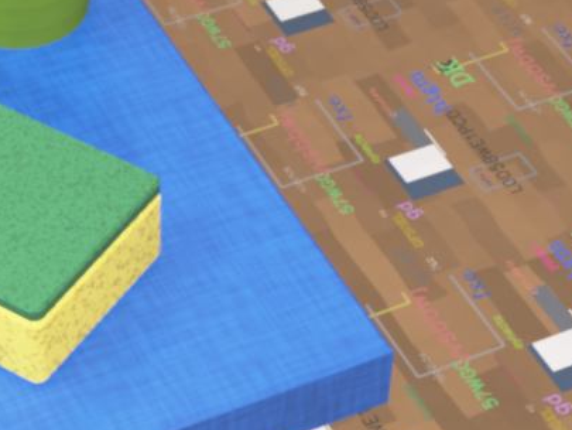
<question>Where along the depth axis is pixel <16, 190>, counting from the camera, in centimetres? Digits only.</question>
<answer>68.8</answer>
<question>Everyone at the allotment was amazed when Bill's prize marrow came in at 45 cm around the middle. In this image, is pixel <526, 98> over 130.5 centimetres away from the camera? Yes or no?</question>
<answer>yes</answer>
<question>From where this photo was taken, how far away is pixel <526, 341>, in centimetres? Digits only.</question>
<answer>153.5</answer>
